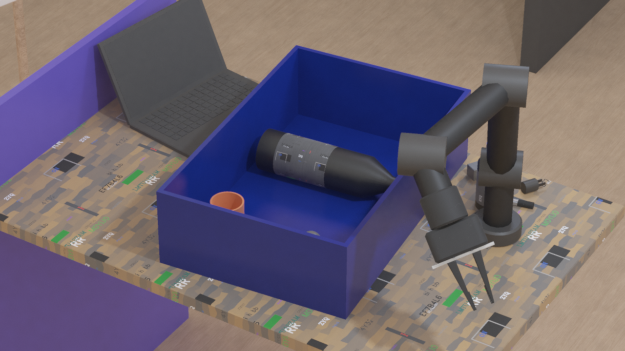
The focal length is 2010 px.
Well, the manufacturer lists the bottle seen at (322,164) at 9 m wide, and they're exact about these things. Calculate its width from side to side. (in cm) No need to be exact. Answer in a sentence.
I think there's been a mix-up: it looks like 9 centimetres, not 9 m.
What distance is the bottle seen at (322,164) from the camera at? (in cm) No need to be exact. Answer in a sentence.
Its depth is about 407 centimetres.
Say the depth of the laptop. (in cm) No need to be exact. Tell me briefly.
Around 438 centimetres.
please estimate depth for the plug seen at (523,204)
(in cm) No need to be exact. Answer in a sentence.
It's roughly 407 centimetres from the lens.
